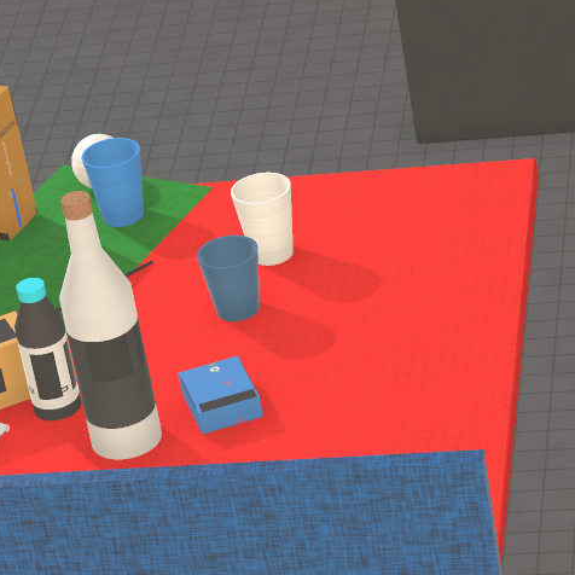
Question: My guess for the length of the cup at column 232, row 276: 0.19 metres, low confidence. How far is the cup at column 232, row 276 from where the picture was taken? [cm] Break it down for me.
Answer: True span ≈ 9.5 cm
Endpoints: (227, 236), (229, 320)
Span in the image = √((229 − 227)² + (320 − 236)²) = 84 px
Focal length ≈ 3310 px
Distance from the camera = focal length × true span / span in the image = 3310 × 9.5 / 84 = 374.3 cm
